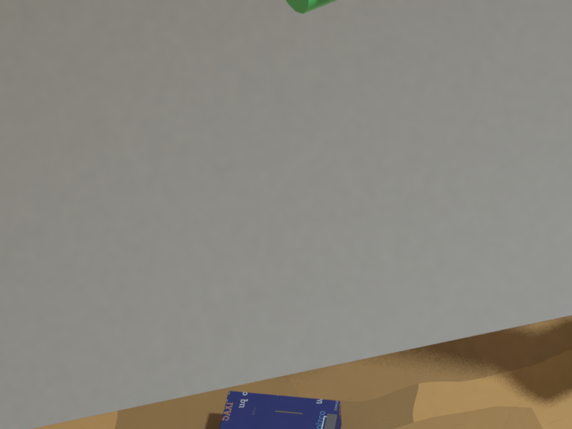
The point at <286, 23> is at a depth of 3.4 metres.
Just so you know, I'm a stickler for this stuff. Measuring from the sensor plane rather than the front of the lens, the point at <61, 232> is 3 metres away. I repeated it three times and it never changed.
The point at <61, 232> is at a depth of 3 metres.
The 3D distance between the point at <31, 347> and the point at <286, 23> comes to 0.74 metres.
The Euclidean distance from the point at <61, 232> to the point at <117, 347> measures 0.24 metres.
